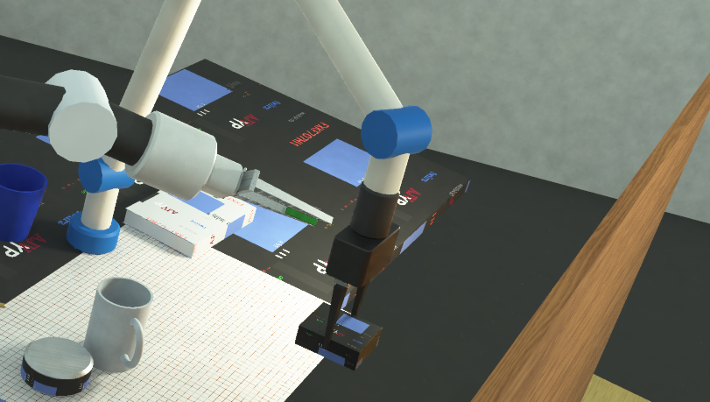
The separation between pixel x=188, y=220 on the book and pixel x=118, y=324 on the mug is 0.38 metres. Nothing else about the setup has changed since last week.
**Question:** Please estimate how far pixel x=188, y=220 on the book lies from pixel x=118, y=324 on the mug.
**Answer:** That's given as 0.38 metres.

